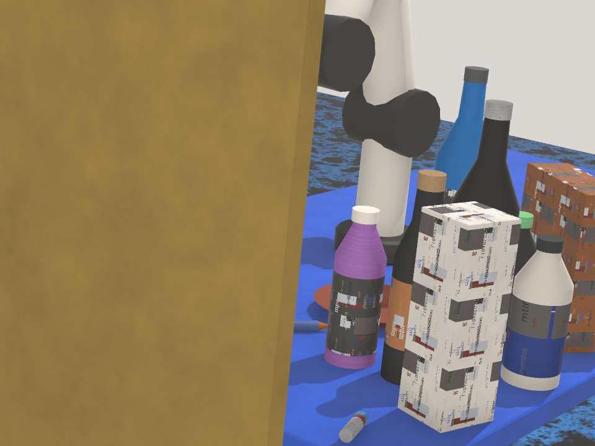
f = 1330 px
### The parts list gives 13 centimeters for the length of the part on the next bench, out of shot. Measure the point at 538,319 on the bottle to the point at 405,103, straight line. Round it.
46 centimeters

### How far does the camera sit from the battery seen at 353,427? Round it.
129 centimeters

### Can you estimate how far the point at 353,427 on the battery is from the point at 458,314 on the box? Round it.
15 centimeters

